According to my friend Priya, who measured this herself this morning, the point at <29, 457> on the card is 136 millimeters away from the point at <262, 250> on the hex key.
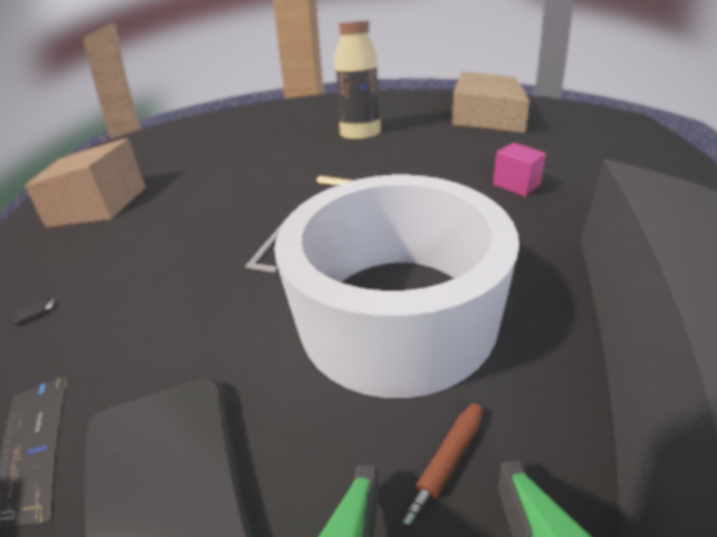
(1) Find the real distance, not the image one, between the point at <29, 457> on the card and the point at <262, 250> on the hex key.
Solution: Straight line: 136 millimeters.
